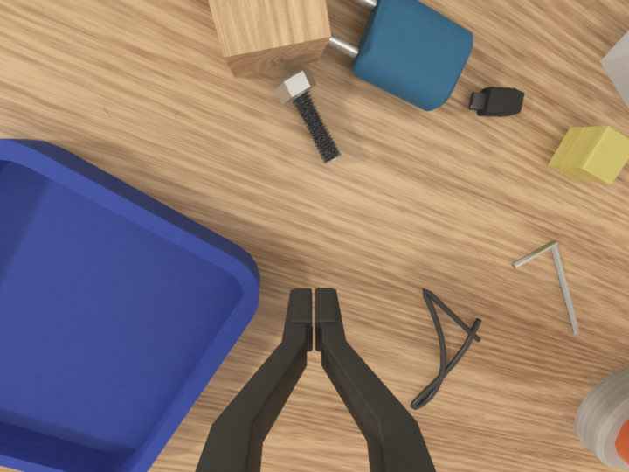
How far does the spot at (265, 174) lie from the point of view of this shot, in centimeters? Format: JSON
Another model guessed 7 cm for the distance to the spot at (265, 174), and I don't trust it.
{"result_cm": 14.6}
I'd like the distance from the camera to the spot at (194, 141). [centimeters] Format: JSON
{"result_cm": 13.7}
